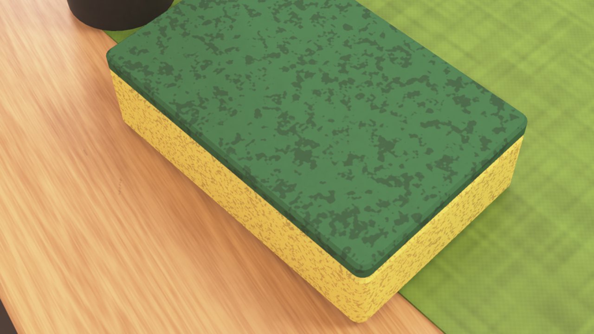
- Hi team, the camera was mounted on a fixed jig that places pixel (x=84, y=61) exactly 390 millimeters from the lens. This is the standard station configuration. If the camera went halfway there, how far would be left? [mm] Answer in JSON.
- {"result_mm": 195}
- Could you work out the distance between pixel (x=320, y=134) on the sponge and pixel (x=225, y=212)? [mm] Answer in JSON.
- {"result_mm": 53}
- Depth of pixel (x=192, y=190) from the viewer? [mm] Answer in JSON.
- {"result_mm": 351}
